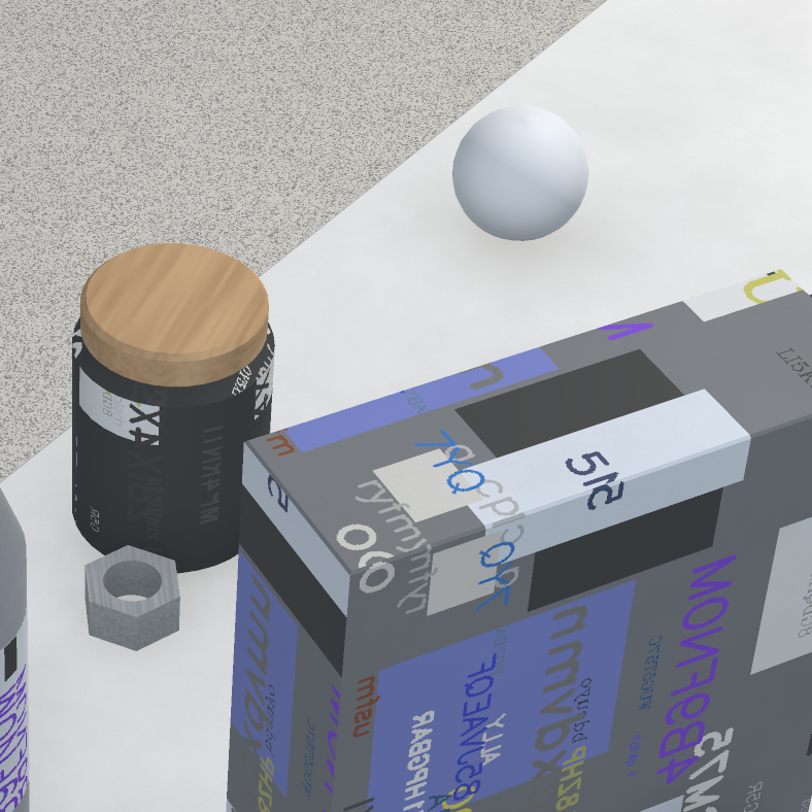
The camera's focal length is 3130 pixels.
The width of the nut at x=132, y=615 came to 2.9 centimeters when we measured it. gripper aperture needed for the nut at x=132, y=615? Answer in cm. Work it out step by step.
Physical size ≈ 2.9 cm (from the question)
No estimate is needed, so the answer is 2.9 cm.
